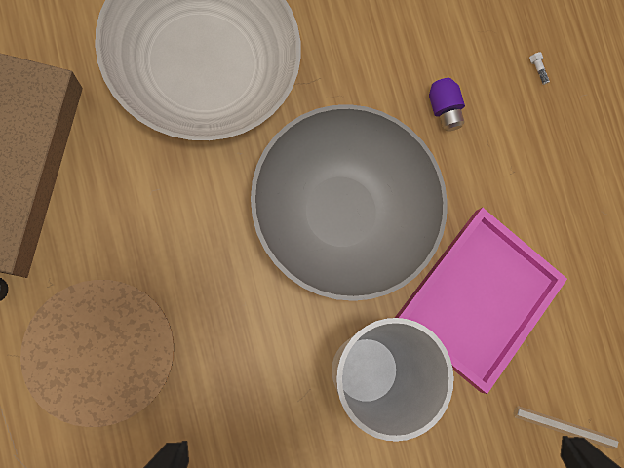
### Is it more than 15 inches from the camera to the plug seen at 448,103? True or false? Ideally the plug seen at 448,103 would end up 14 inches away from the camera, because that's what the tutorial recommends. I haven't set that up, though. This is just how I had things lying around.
true

